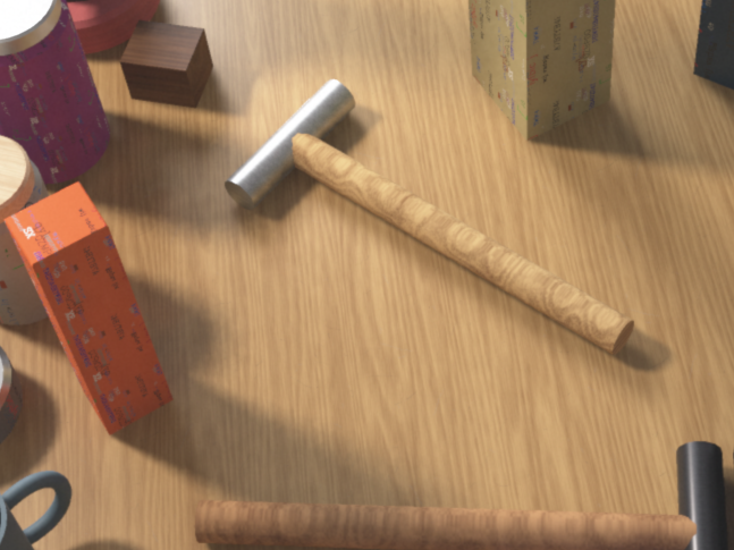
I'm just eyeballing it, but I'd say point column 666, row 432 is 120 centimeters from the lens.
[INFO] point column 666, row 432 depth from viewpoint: 95.1 centimeters
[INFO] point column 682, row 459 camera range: 91.6 centimeters
